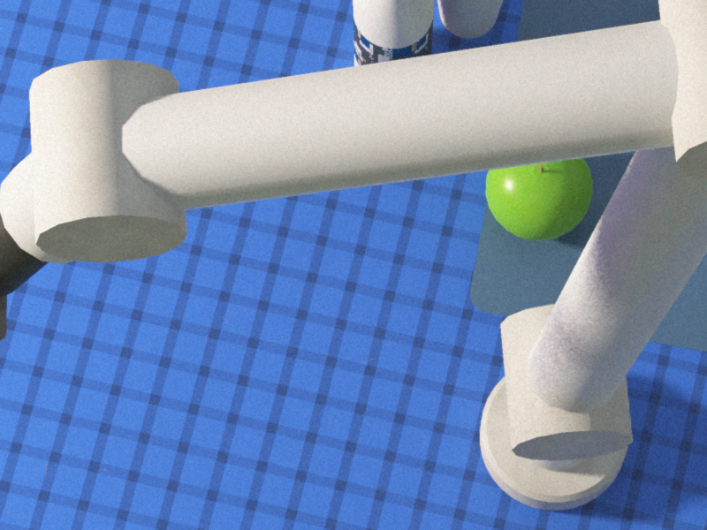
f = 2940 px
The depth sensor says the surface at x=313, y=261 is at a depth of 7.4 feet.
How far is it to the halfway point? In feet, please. 3.7 feet.
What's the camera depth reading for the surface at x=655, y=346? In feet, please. 7.3 feet.
